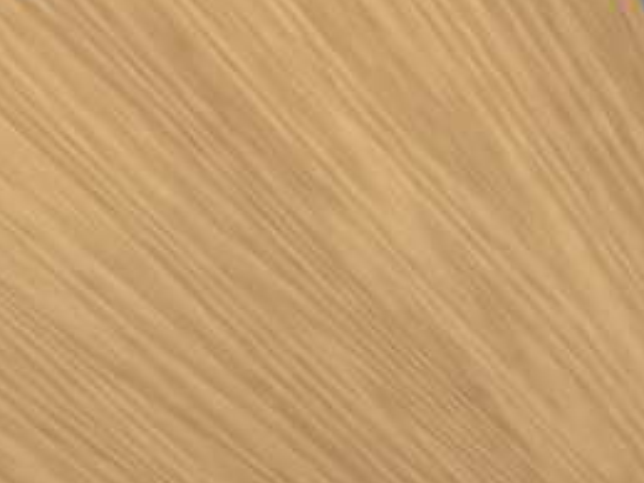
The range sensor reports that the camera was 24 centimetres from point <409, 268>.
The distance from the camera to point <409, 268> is 24 centimetres.
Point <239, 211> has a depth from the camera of 23 centimetres.
